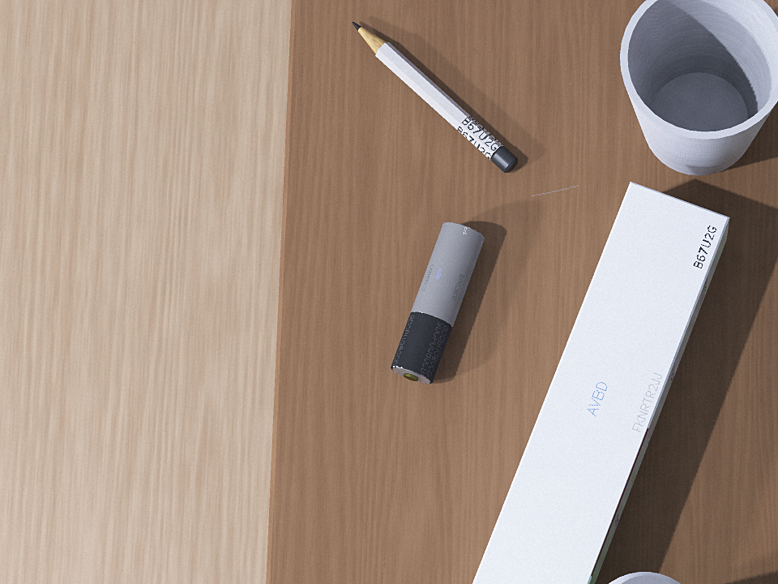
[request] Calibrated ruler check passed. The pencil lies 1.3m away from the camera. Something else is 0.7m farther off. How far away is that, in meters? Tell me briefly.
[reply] That comes to 2m.
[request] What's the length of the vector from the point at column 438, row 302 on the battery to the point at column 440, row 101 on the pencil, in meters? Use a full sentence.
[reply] The vector from the point at column 438, row 302 on the battery to the point at column 440, row 101 on the pencil has a length of 0.09m.
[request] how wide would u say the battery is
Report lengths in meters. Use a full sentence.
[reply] The span of the battery from edge to edge is 0.02m.
